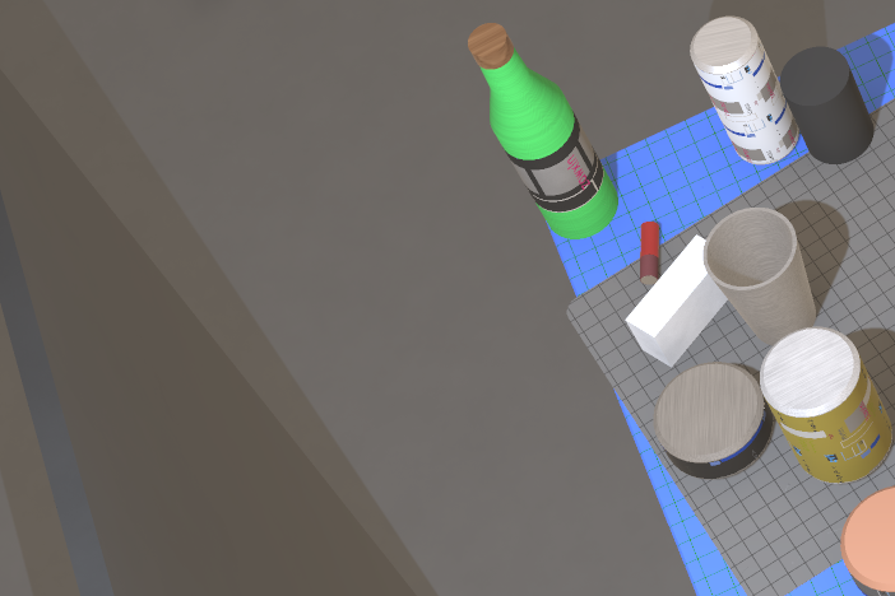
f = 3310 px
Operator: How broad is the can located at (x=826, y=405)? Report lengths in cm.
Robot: 7 centimeters
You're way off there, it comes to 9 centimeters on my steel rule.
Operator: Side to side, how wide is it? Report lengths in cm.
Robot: 9 centimeters
